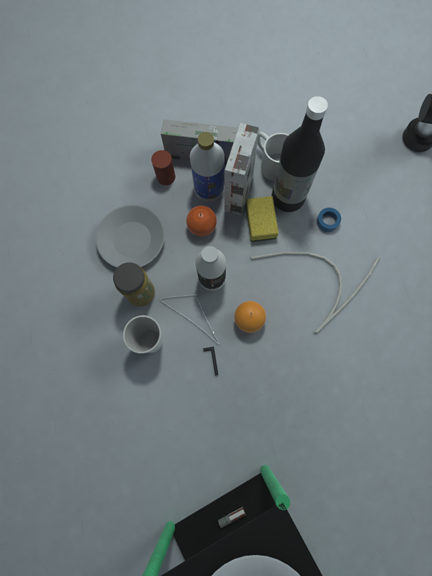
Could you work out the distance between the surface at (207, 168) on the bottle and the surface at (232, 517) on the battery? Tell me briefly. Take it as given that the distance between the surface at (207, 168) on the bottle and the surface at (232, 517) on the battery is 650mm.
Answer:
650mm
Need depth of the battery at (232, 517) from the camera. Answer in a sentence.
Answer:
It's 743mm away.
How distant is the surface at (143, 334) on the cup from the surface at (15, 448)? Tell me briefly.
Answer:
325mm
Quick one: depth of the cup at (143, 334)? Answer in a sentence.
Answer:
The depth is 847mm.
